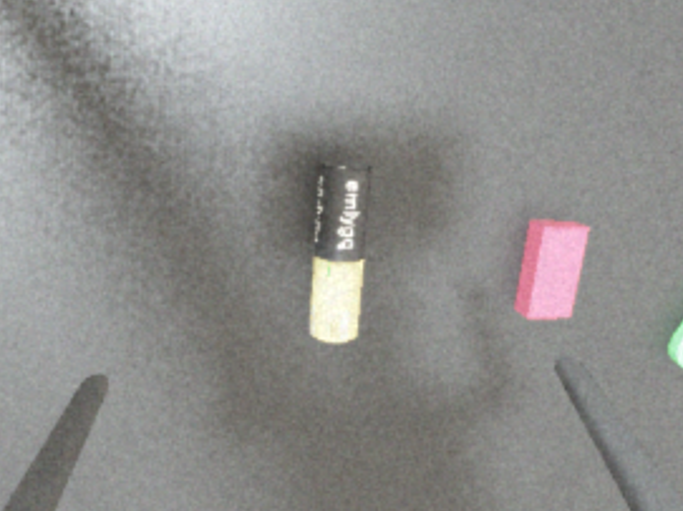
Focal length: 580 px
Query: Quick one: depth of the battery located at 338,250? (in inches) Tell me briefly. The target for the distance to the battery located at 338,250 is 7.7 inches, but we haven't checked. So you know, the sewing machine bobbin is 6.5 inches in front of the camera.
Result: The depth is 8.1 inches.
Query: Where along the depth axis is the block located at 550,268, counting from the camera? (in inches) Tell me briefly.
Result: It's about 9.3 inches away.
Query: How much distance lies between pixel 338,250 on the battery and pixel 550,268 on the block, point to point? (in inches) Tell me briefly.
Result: Approximately 3.5 inches.
